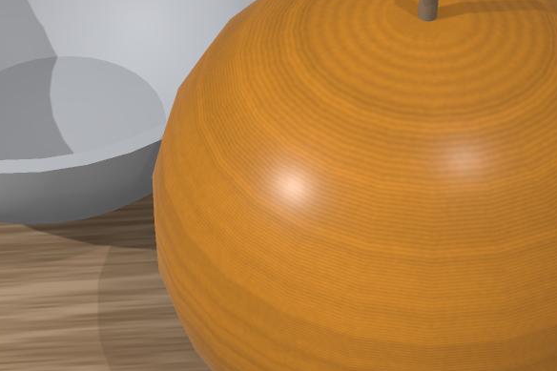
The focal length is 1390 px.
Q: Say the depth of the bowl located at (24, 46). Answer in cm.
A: 27.9 centimeters.
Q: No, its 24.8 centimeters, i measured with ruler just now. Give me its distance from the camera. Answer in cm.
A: 24.8 centimeters.
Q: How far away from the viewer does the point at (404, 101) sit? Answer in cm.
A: 15.3 centimeters.
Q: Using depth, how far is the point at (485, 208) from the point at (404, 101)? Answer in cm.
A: 1.5 centimeters.
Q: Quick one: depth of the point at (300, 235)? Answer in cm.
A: 15.3 centimeters.
